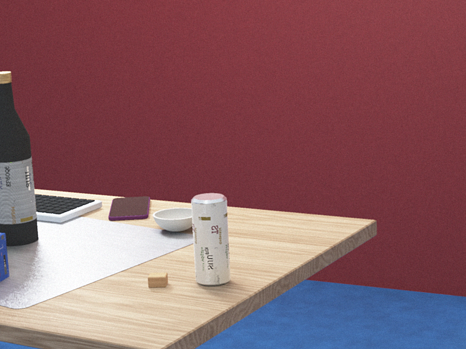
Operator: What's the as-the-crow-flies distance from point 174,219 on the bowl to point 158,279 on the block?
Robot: approximately 0.3m
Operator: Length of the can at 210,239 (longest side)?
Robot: approximately 0.14m
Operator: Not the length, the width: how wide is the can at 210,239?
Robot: approximately 0.05m
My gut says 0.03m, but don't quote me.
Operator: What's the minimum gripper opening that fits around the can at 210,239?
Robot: approximately 0.05m
